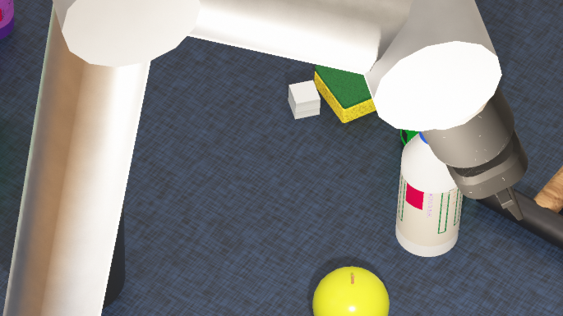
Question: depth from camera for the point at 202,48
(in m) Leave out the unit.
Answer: 3.03

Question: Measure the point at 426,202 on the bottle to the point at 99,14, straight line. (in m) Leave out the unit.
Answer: 0.75

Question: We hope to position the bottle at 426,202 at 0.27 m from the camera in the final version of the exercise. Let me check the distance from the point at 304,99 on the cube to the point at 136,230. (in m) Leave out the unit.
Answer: 0.2

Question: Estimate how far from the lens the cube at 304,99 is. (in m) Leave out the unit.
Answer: 2.96

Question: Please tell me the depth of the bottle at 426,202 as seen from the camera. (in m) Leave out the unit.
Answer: 2.82

